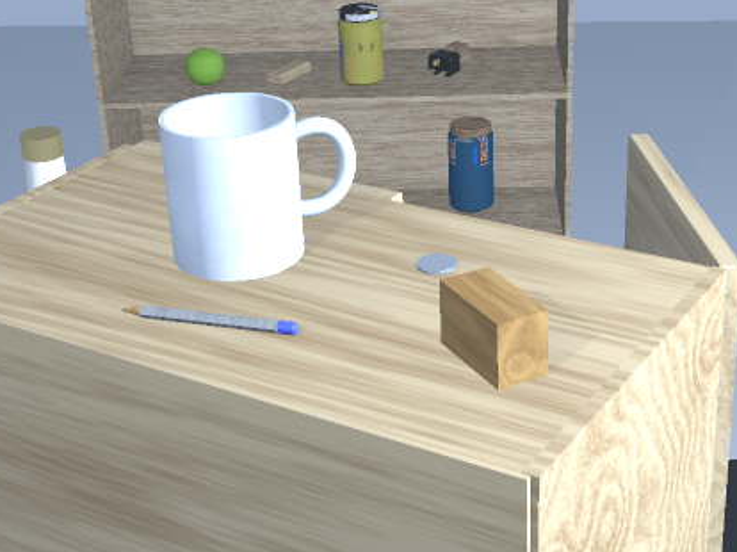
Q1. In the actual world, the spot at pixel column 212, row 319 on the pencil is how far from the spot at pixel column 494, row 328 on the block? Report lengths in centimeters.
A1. 16.5

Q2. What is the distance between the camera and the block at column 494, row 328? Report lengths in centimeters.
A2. 70.2

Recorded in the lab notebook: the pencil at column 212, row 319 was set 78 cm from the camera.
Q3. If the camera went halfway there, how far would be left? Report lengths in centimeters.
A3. 39

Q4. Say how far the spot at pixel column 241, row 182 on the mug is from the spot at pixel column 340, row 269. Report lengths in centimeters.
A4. 7.9

